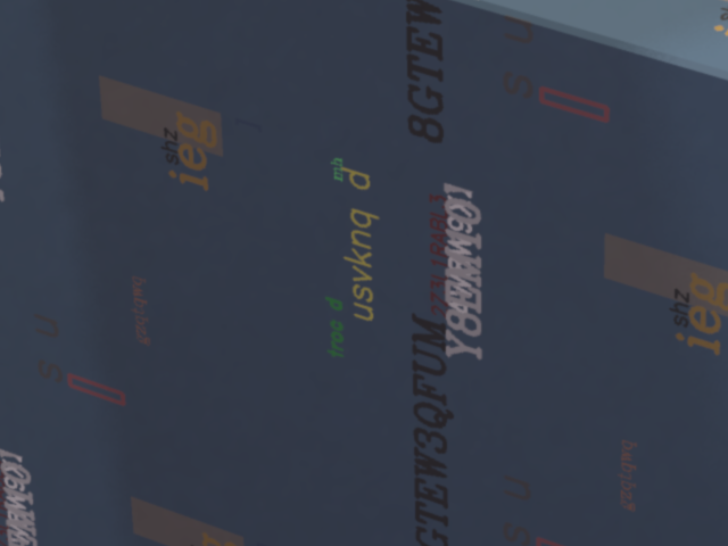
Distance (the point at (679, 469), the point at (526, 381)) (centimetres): 2.6
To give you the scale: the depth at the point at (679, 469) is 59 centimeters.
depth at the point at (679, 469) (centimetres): 59
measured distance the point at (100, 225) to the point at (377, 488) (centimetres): 5.9
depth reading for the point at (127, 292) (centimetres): 62.8
